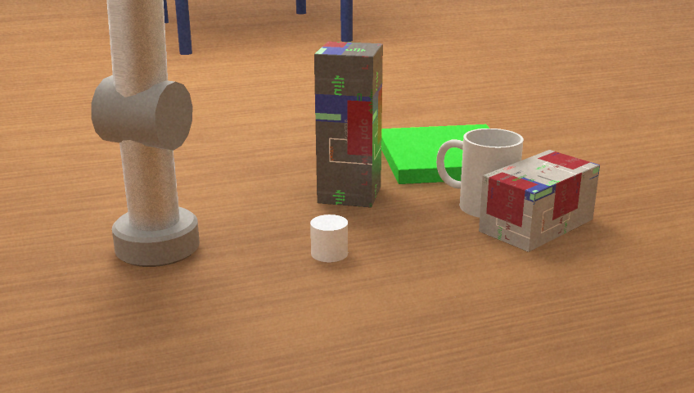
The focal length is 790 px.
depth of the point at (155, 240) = 0.838 m
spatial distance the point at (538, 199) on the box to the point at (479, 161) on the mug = 0.103 m
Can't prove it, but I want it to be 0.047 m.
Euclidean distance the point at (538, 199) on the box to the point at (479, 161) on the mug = 0.103 m
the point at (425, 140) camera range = 1.16 m
